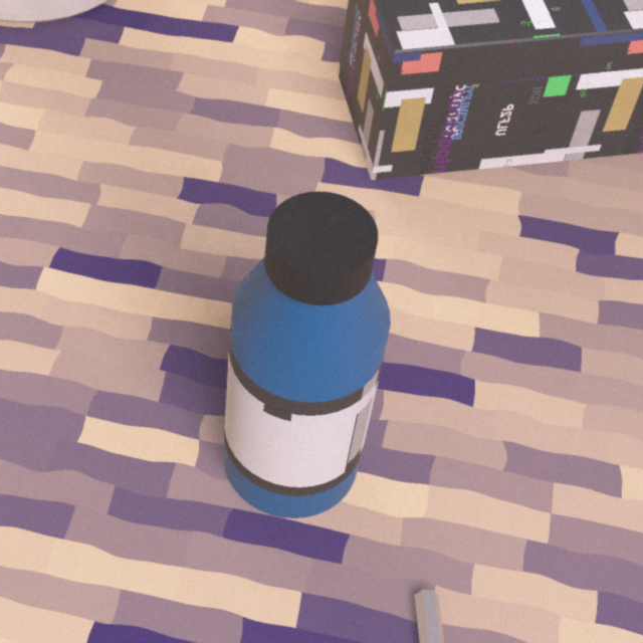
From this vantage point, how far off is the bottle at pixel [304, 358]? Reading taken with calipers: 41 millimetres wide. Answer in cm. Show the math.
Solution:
True span = 4.1 cm (your figure)
Endpoints: (229, 349), (382, 360)
Span in the image = √((382 - 229)² + (360 - 349)²) = 153 px
Focal length ≈ 1250 px
Distance from the camera = focal length · true span / span in the image = 1250 · 4.1 / 153 = 33.5 cm
